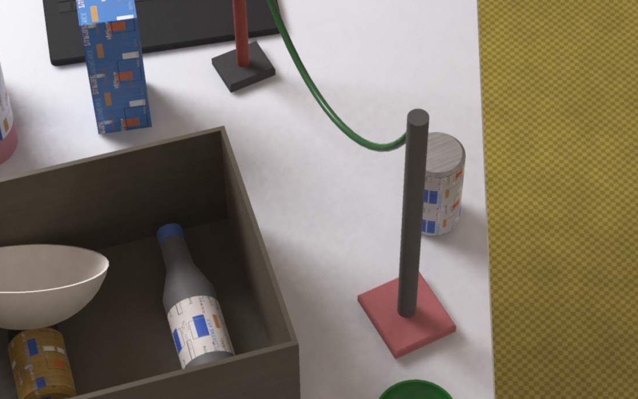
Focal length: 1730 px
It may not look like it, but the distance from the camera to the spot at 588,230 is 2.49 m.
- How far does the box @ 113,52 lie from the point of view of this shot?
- 1.75 m.
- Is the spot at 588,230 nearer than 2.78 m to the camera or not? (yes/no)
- Yes
